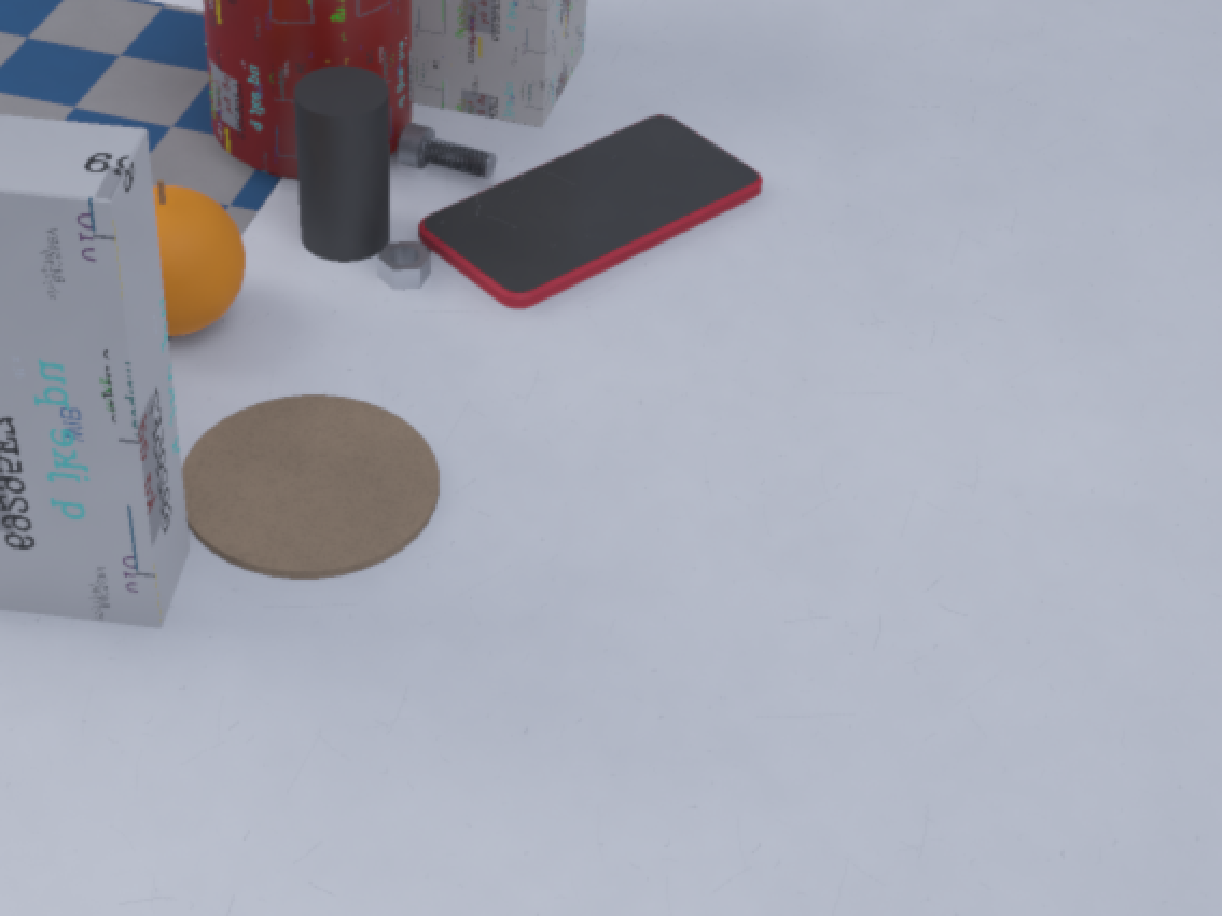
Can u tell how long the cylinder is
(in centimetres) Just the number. 7.9
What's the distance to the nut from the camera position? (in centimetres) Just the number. 83
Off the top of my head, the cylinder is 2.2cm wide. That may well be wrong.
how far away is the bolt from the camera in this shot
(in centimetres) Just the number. 89
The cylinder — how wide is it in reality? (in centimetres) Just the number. 3.6
